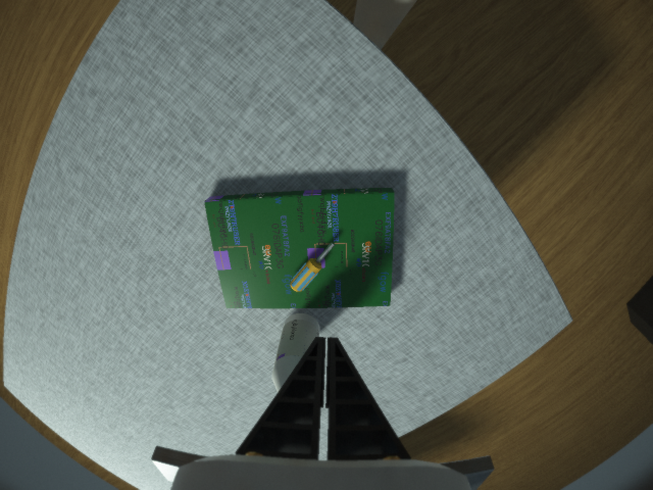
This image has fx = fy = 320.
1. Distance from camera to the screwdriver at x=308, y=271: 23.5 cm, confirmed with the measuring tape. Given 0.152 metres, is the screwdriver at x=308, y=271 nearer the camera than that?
No.
